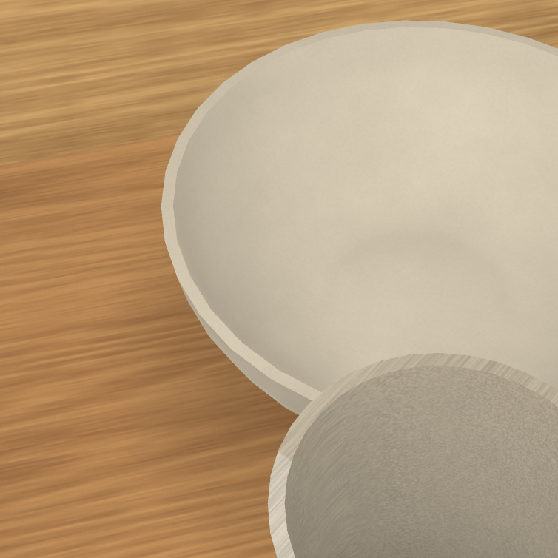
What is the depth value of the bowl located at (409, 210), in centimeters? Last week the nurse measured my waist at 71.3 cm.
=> 34.9 cm.
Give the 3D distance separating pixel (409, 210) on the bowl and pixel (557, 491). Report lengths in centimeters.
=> 13.6 cm.
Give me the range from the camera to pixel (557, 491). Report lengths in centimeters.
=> 22.9 cm.
